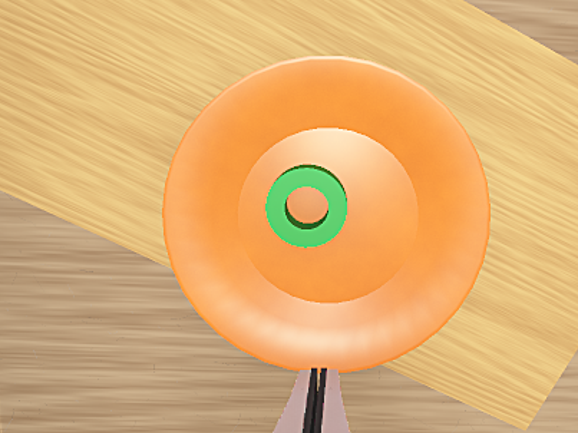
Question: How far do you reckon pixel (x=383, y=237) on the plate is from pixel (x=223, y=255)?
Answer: 12.4 centimeters

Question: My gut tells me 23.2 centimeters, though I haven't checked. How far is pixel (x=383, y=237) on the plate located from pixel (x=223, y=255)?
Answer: 12.4 centimeters

